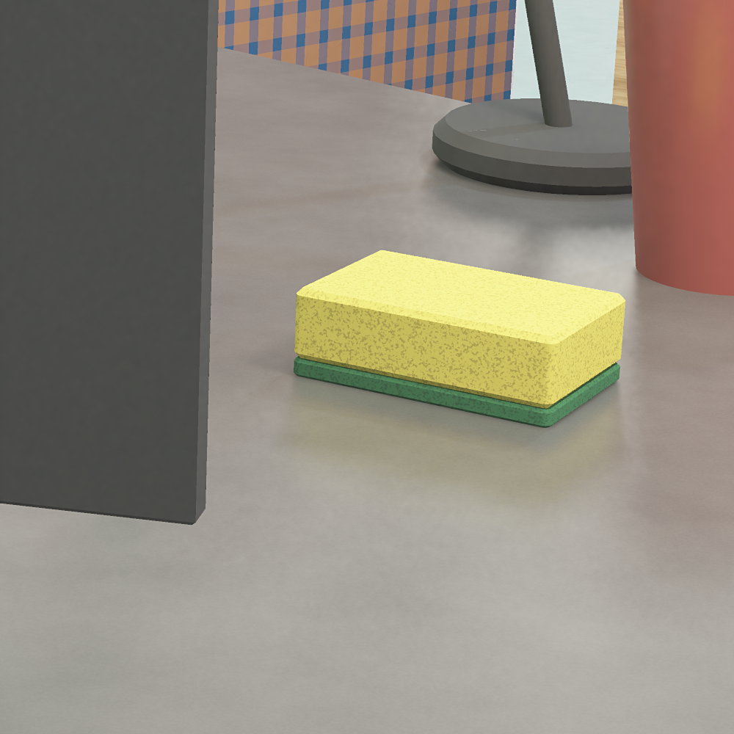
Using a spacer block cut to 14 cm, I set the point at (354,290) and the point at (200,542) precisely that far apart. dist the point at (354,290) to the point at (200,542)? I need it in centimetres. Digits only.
14
